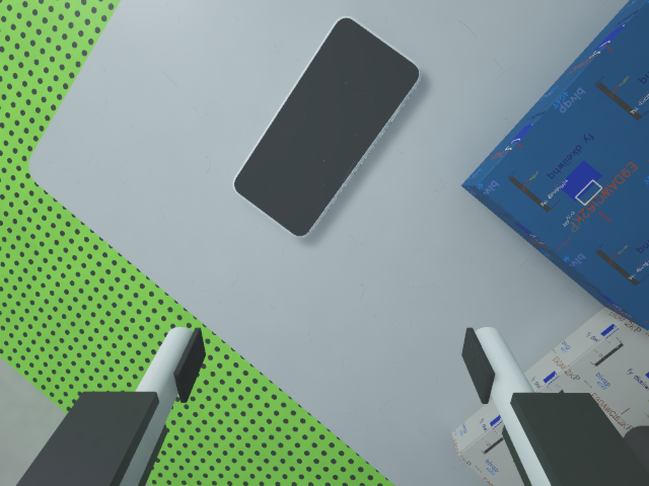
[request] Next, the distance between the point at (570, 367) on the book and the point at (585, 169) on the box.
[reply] 140 mm
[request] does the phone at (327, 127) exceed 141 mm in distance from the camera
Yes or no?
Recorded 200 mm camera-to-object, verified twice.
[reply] yes
